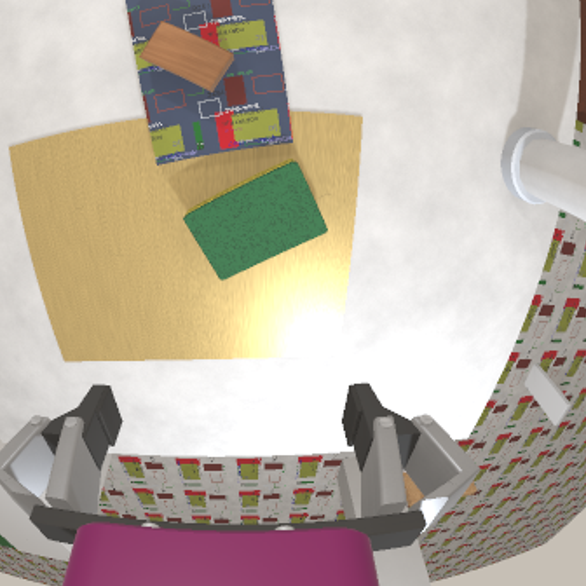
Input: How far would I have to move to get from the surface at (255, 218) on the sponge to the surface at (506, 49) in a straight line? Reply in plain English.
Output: About 34.4 cm.
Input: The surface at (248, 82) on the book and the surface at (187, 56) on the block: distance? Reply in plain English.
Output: Approximately 6.2 cm.
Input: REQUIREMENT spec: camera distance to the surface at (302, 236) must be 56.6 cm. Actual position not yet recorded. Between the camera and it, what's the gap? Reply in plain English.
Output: Maybe 33.5 cm.
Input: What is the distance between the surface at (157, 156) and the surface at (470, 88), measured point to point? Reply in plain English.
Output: Somewhere around 32.3 cm.
